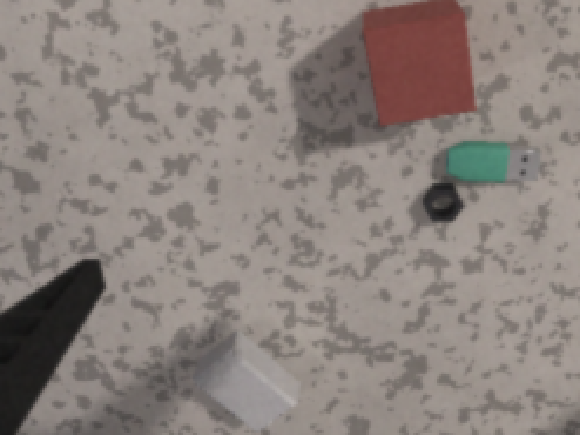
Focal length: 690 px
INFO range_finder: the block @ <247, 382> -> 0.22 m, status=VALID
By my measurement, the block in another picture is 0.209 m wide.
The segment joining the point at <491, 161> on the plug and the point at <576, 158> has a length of 0.027 m.
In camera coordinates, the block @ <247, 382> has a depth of 0.22 m.
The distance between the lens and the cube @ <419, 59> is 0.156 m.
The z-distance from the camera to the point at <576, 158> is 0.188 m.
